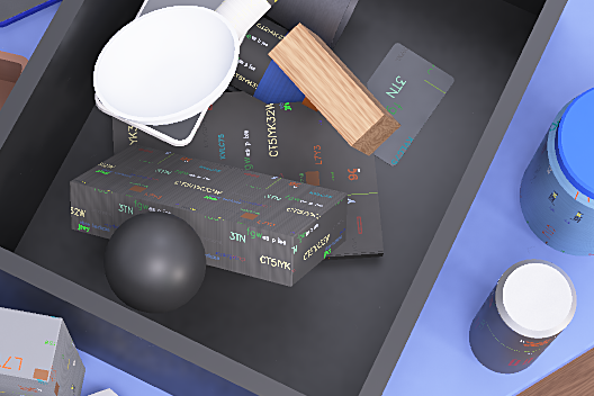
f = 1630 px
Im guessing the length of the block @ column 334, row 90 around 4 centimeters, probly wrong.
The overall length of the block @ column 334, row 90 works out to 10 centimeters.
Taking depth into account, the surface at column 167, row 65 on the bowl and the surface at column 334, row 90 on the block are 12 centimeters apart.
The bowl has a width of 10 centimeters.
